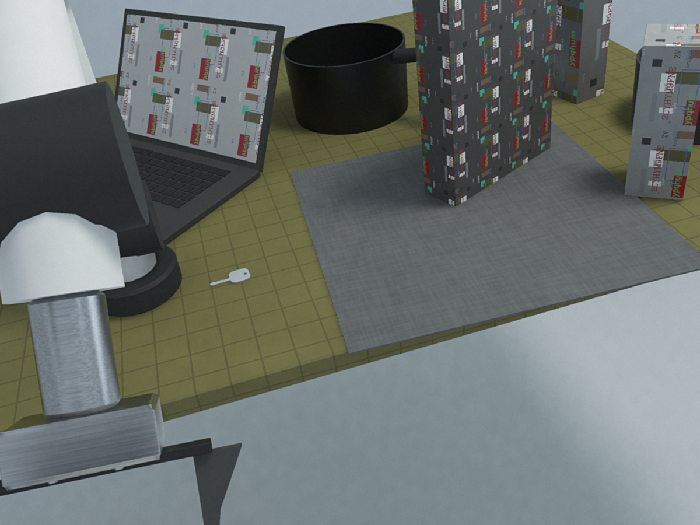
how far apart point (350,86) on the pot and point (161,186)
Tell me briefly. ~0.323 m
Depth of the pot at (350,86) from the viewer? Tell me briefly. Approximately 1.099 m.
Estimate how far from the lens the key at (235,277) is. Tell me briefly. It's roughly 0.863 m from the lens.
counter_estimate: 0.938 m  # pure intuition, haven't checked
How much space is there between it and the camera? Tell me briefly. The camera is 0.863 m from the key at (235,277).
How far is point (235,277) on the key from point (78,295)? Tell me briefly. That's roughly 0.472 m.
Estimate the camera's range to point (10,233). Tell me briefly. Roughly 0.377 m.
